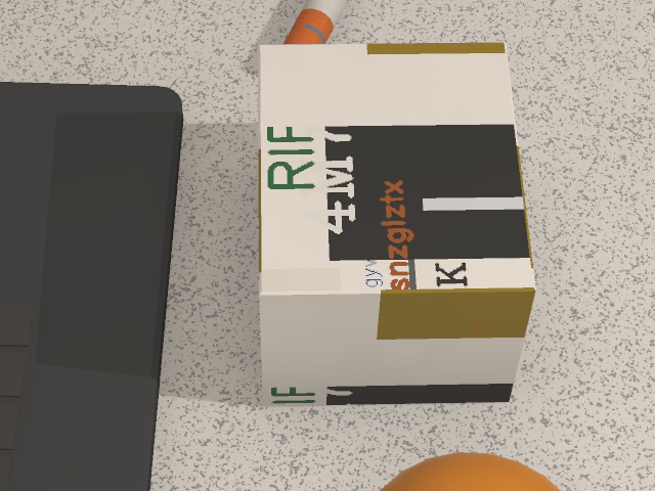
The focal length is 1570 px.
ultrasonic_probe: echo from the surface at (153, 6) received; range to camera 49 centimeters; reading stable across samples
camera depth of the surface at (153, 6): 49 centimeters
